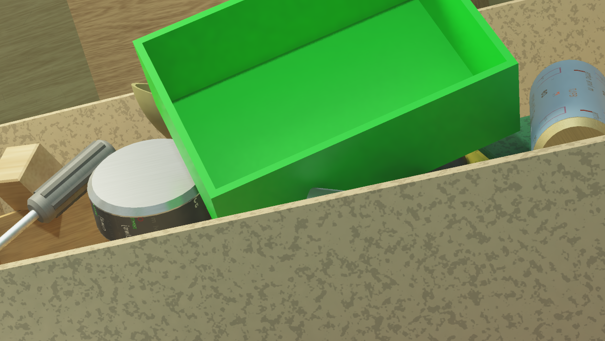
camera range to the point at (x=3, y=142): 115 centimeters
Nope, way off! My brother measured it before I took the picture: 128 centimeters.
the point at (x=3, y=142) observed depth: 128 centimeters
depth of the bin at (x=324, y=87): 97 centimeters
